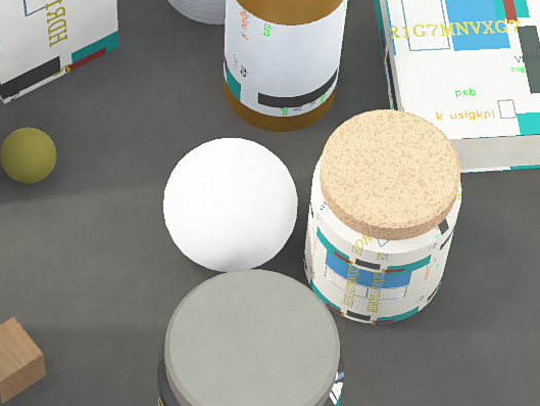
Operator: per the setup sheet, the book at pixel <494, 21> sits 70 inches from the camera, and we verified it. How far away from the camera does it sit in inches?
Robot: 70 inches.
